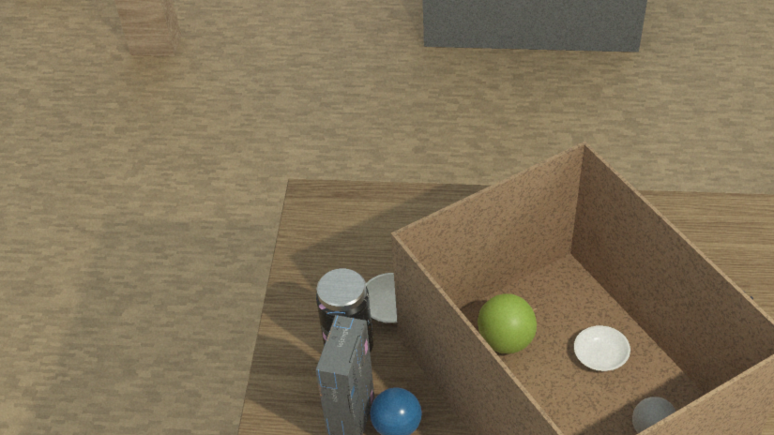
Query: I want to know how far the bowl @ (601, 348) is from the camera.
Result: ~1.5m
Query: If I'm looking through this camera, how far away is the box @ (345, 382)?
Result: ~1.3m
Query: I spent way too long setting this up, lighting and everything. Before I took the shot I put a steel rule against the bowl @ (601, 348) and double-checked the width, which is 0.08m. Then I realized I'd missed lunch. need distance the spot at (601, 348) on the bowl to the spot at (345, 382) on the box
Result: ~0.42m
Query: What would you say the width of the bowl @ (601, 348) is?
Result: 0.08m
